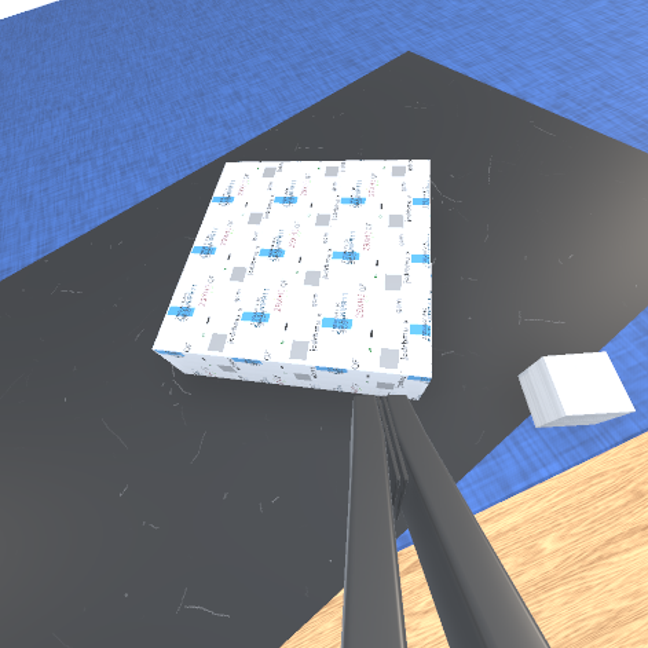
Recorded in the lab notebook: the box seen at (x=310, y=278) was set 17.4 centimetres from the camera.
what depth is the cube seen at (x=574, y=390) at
about 14.7 centimetres

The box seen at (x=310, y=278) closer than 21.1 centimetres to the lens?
yes

